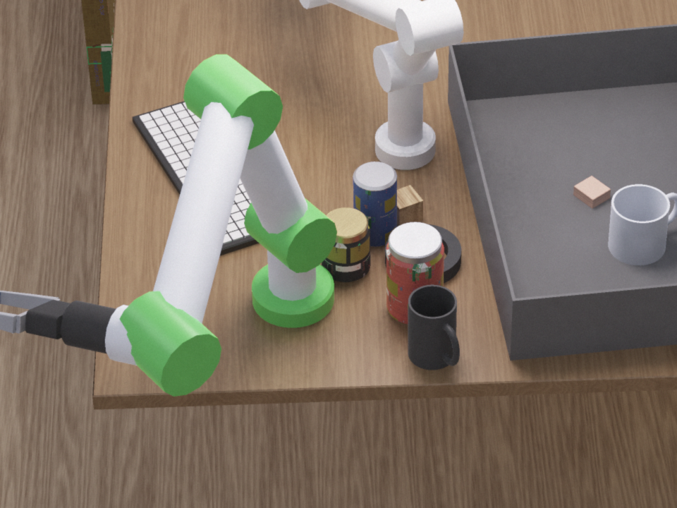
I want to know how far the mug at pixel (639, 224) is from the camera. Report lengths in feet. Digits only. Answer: 12
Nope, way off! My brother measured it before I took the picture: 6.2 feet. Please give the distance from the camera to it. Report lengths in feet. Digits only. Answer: 6.2
